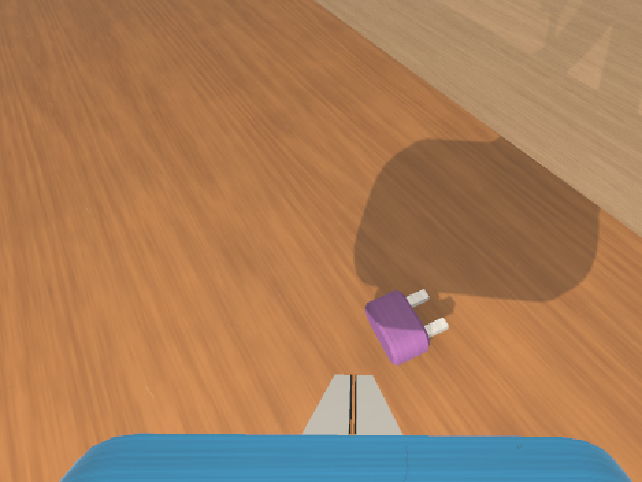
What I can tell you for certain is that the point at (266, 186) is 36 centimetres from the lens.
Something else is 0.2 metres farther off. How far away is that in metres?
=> 0.56 metres
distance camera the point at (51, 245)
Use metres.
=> 0.348 metres
